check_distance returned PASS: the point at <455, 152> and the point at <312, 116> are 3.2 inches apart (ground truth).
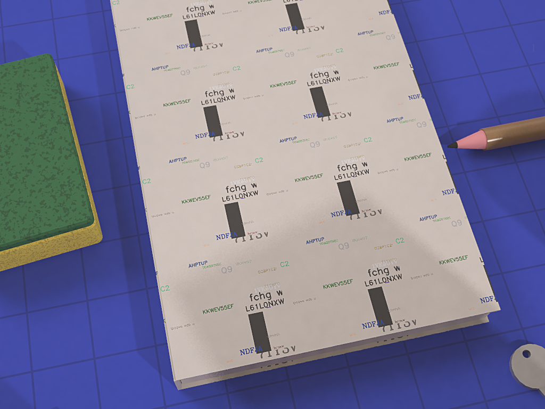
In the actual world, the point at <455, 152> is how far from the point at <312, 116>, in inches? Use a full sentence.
The vector from the point at <455, 152> to the point at <312, 116> has a length of 3.2 inches.
